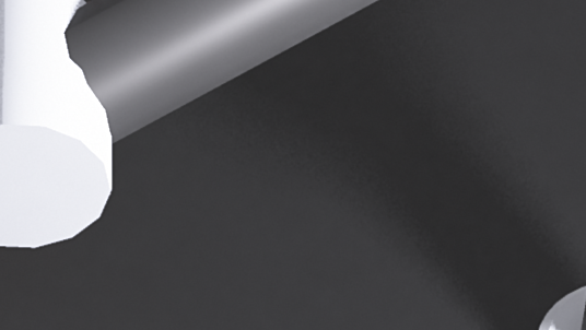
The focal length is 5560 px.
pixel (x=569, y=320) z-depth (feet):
7
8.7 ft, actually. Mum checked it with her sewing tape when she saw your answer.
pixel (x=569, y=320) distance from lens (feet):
8.7
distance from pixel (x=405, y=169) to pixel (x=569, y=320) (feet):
0.5
